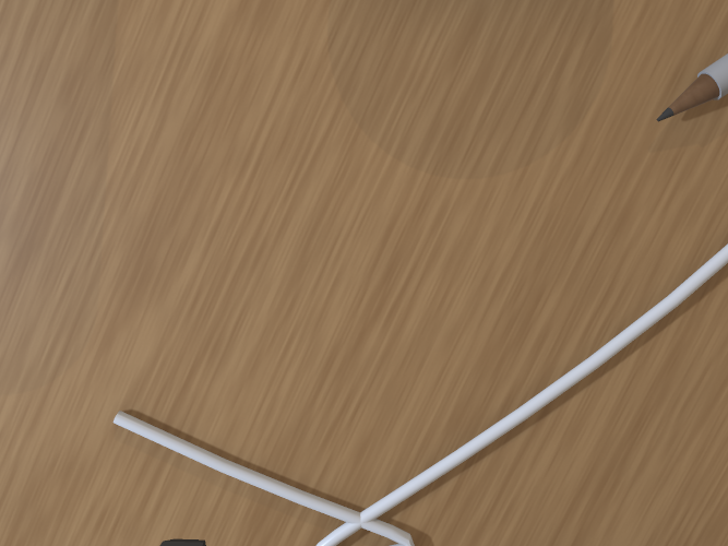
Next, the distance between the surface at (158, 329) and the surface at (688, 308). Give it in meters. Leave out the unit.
0.238
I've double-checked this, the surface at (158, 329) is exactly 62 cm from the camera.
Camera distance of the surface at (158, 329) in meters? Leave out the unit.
0.62
